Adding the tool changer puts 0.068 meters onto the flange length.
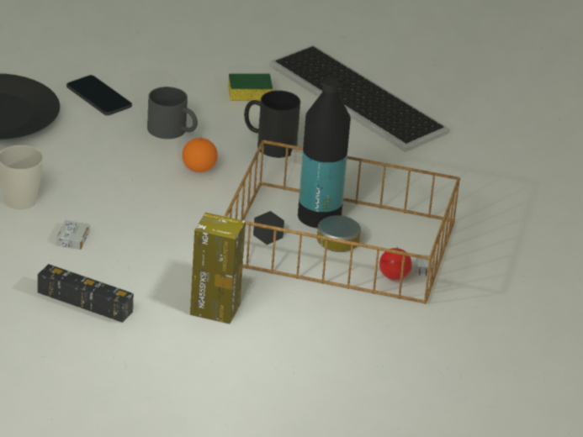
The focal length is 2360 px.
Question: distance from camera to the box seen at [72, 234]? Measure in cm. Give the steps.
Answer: Real span ~ 5.6 cm
Edges: (59, 232), (87, 237)
Apparent span = sqrt((87 - 59)**2 + (237 - 232)**2) = 28 px
Depth = focal length * real span / apparent span = 2360 * 5.6 / 28 = 472.0 cm
